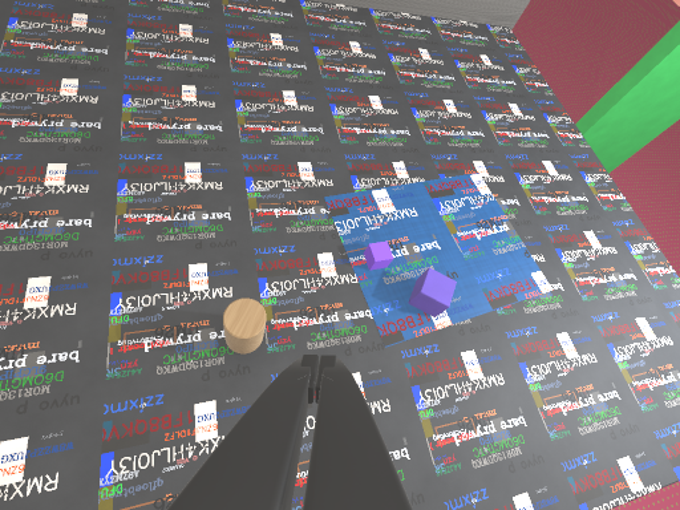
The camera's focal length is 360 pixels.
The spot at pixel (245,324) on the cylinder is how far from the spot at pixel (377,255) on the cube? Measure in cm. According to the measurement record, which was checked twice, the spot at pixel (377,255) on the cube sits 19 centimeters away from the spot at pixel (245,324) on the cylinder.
19 centimeters
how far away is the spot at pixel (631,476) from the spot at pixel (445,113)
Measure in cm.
59.6 centimeters
